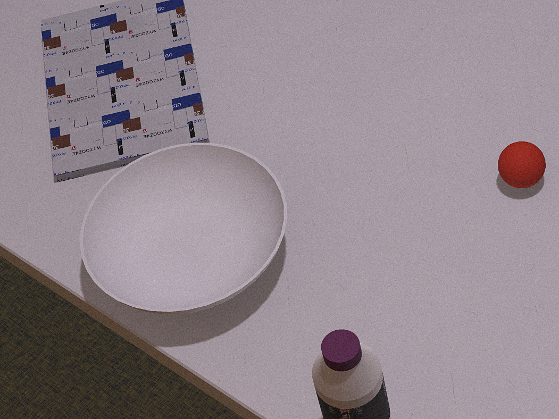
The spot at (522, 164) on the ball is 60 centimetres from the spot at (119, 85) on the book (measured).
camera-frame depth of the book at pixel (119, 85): 198.2 centimetres
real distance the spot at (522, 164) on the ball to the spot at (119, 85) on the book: 60 centimetres
